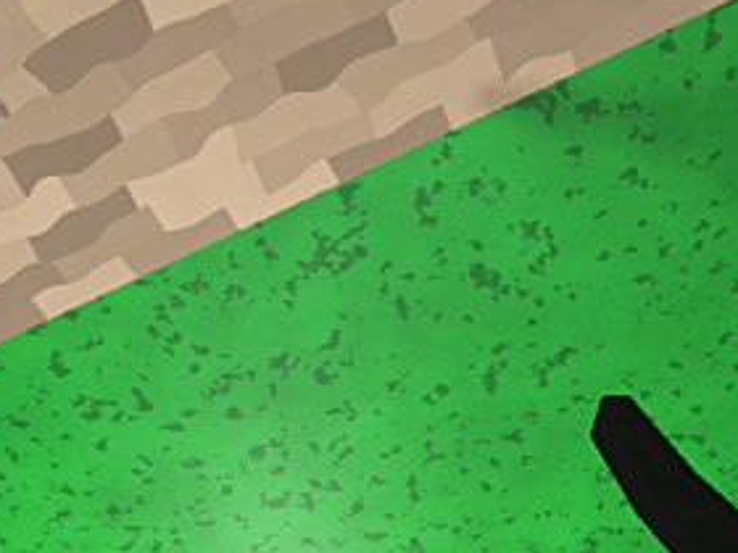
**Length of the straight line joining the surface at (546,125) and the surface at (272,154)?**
approximately 125 millimetres

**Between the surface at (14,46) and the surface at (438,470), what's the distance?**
approximately 328 millimetres

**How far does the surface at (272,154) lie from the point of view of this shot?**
approximately 334 millimetres

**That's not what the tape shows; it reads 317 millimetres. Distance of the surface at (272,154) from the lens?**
317 millimetres

